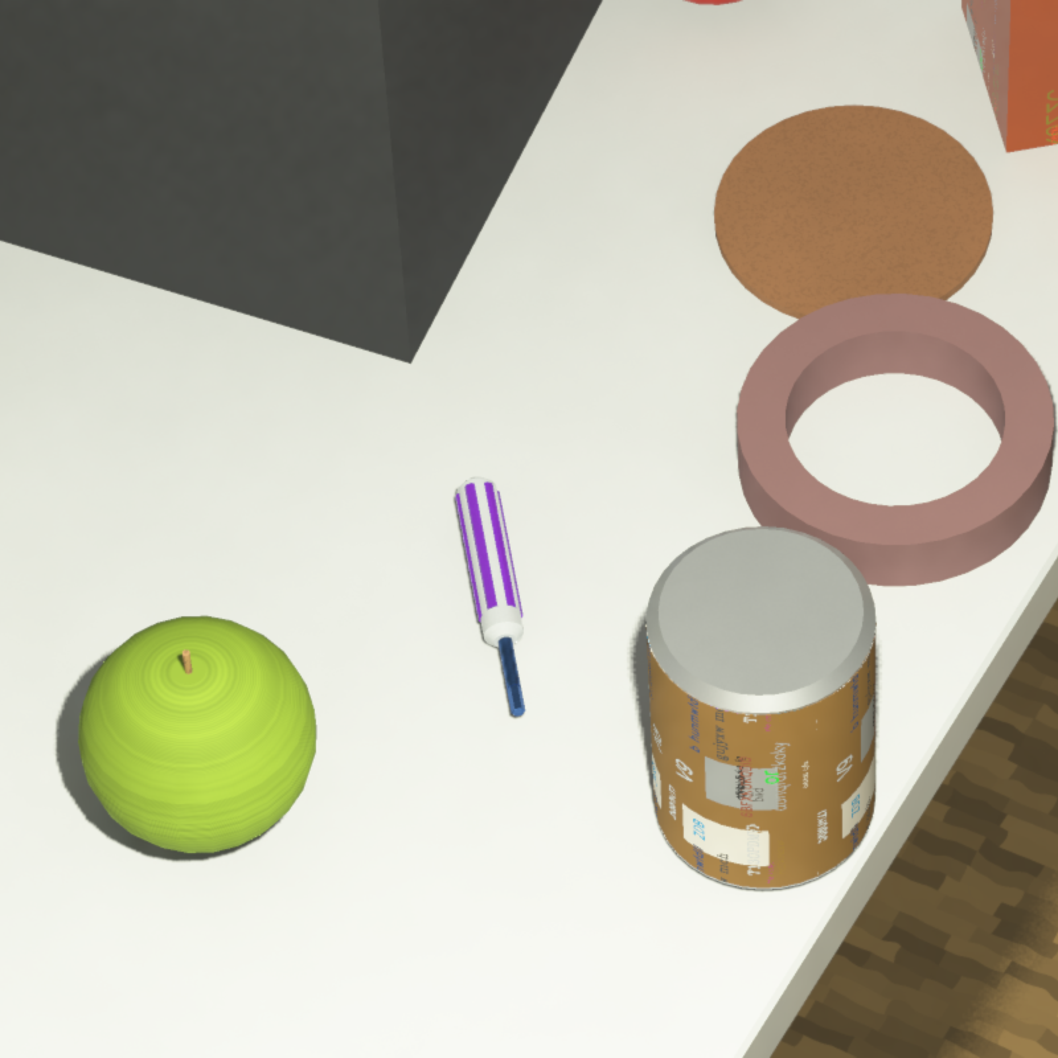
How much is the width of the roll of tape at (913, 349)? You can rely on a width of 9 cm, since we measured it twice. 9 cm.
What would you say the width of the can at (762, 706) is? 6 cm.
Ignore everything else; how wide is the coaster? 8 cm.
